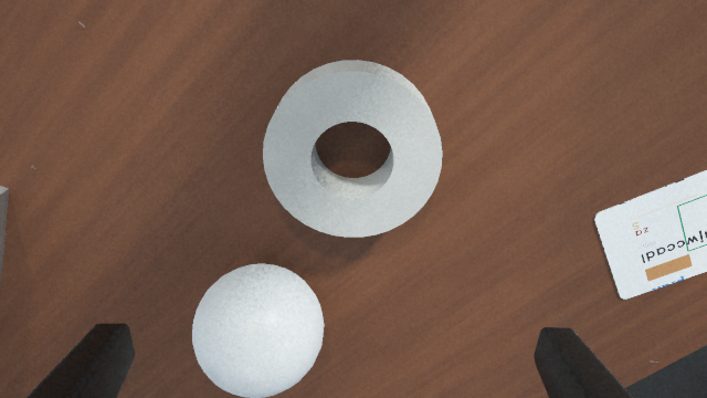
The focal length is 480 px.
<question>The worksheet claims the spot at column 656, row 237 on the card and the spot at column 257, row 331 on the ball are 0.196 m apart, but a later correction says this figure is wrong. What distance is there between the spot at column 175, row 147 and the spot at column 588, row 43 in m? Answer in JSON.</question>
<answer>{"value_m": 0.17}</answer>
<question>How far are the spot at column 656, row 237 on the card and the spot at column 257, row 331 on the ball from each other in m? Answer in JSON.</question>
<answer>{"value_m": 0.182}</answer>
